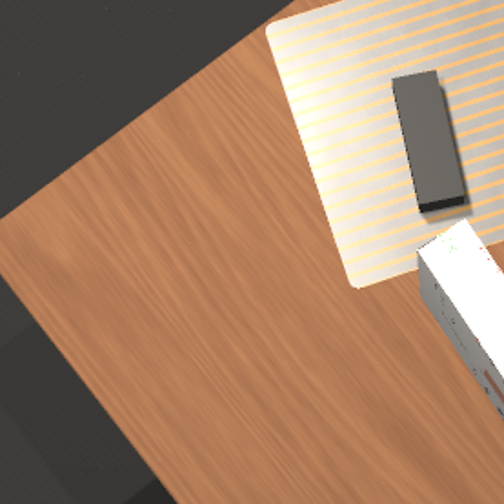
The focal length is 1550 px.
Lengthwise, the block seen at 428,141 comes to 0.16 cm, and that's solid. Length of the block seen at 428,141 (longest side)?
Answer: It looks closer to 0.16m, so I'd double-check that 0.16 cm.
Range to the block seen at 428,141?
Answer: 1.79m
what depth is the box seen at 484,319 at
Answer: 1.56m
